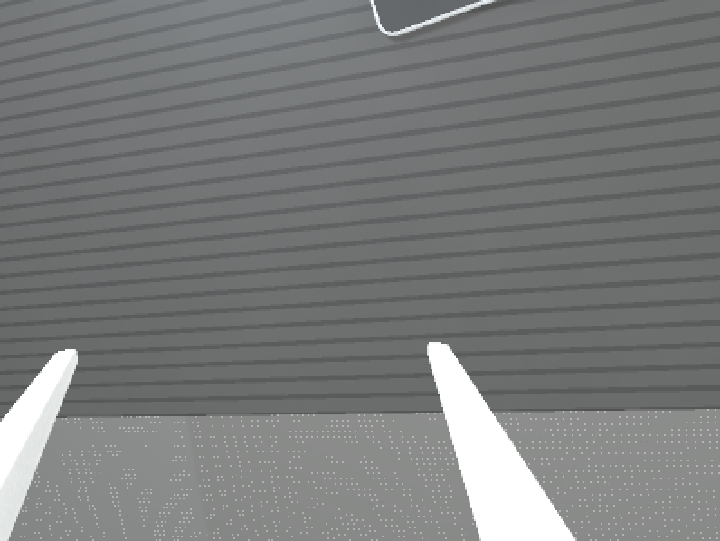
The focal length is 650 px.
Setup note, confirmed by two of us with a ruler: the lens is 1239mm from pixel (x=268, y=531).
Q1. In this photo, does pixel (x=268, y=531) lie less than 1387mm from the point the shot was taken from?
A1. yes

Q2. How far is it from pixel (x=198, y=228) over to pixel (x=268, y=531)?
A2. 986mm

